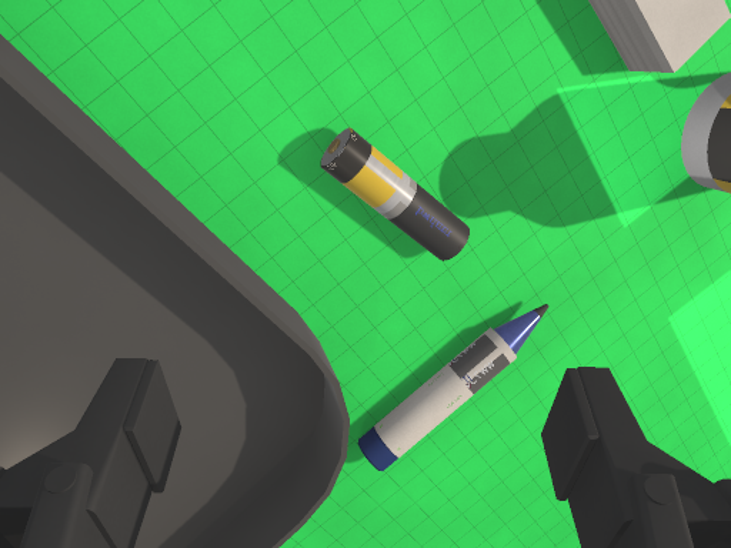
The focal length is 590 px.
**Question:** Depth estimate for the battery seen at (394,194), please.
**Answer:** 220mm

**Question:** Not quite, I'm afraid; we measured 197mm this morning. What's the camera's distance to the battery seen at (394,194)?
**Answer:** 197mm

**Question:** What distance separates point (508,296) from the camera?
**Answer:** 245mm

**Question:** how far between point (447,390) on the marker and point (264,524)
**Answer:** 88mm

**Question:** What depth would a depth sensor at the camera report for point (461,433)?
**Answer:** 263mm

